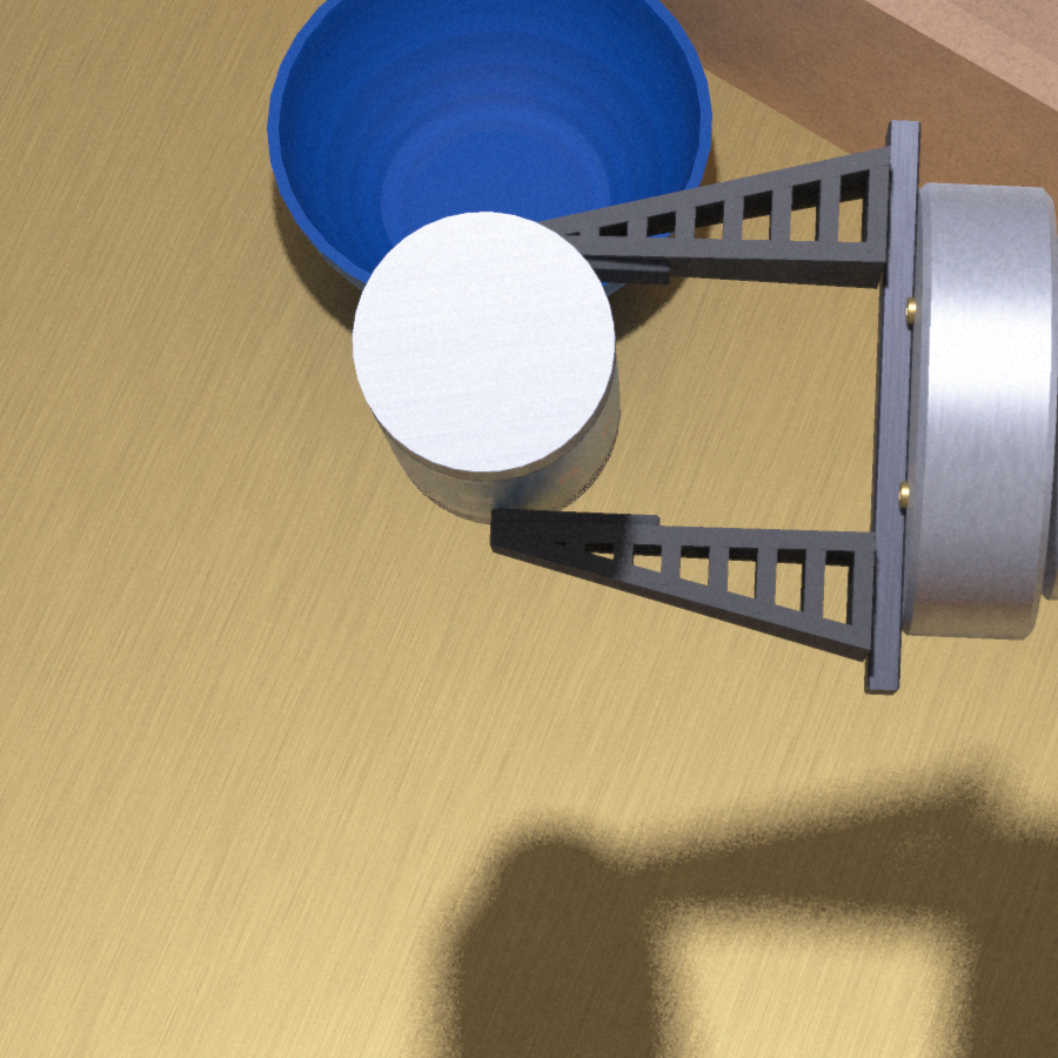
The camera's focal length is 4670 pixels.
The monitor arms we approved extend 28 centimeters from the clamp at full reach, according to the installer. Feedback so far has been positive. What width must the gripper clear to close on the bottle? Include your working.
Depth ≈ 79.5 cm
Endpoints: (363, 389), (615, 343)
Apparent span = sqrt((615 - 363)^2 + (389 - 343)^2) = 256 px
Physical span = depth * apparent span / focal length = 79.5 * 256 / 4670 = 4.4 cm
